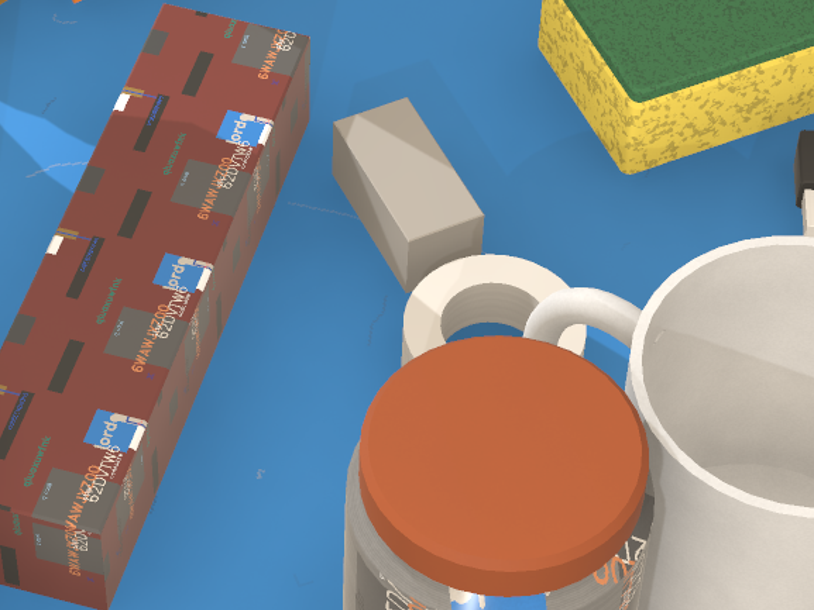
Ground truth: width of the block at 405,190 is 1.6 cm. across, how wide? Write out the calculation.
Real span = 1.6 cm (as stated)
There's nothing to calculate: the width is 1.6 cm.
